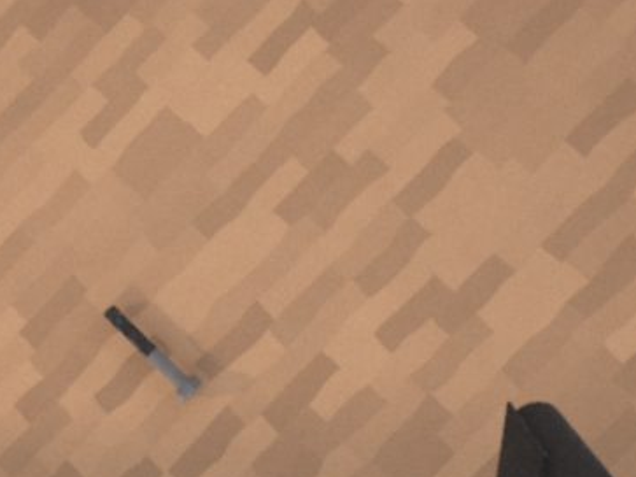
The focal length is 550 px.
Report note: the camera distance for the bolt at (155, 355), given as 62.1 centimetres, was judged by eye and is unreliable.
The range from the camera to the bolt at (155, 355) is 17.3 centimetres.
